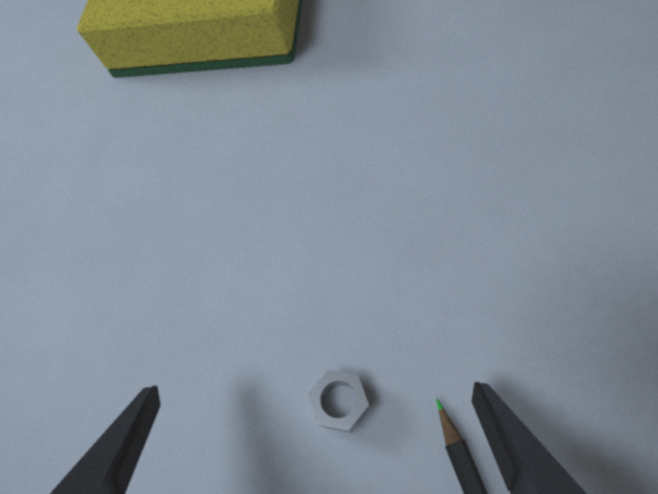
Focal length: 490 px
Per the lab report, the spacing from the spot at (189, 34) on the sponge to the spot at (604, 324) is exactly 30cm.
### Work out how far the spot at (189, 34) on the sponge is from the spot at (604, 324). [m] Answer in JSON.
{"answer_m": 0.3}

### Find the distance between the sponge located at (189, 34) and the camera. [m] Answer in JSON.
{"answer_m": 0.325}

